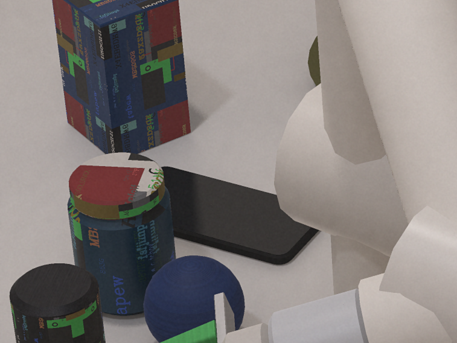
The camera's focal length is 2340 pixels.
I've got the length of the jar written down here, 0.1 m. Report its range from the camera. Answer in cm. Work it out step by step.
Real size = 10.0 cm (given)
Endpoints: (113, 153), (130, 315)
Apparent size = sqrt((130 - 113)^2 + (315 - 153)^2) = 163 px
Depth = focal length * real size / apparent size = 2340 * 10.0 / 163 = 143.6 cm
